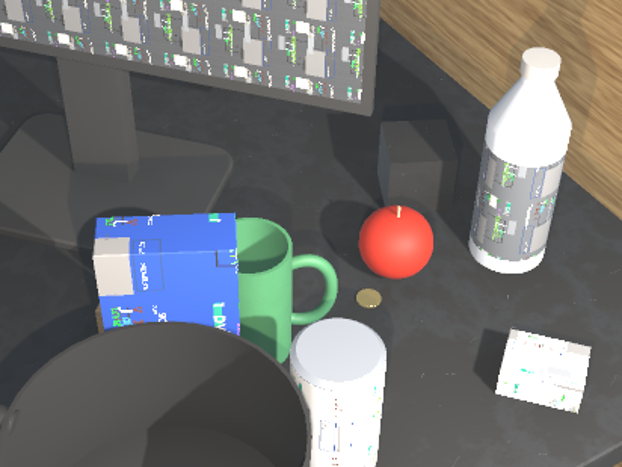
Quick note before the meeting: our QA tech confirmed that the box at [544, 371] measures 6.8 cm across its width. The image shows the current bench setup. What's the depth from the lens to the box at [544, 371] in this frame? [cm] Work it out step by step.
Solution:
True span ≈ 6.8 cm, as given
Opposite edges: (504, 361), (585, 380)
Apparent span = √((585 − 504)² + (380 − 361)²) = 83 px
Focal length ≈ 1140 px
Depth = focal length × true span ÷ apparent span = 1140 × 6.8 ÷ 83 = 93.4 cm
